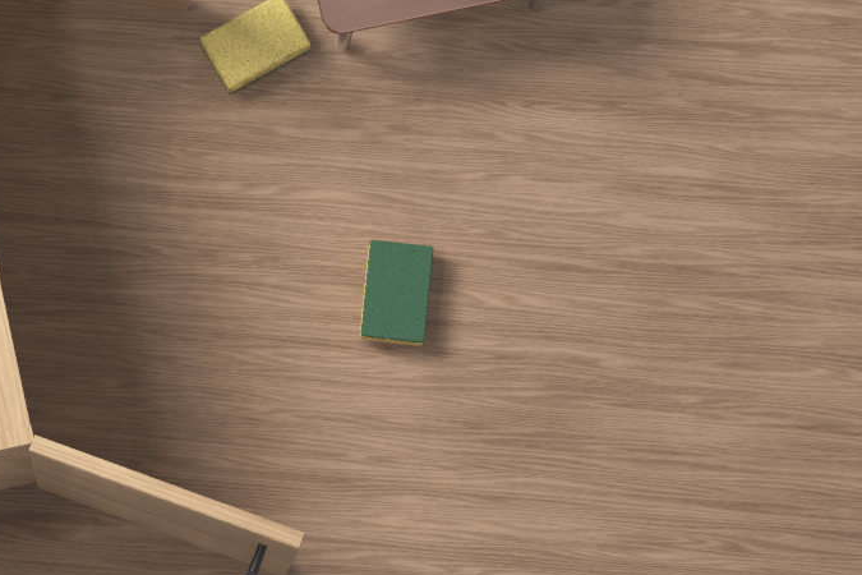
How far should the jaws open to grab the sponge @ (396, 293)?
around 6 cm

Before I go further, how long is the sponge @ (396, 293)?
around 9 cm

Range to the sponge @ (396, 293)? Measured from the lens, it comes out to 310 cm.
310 cm

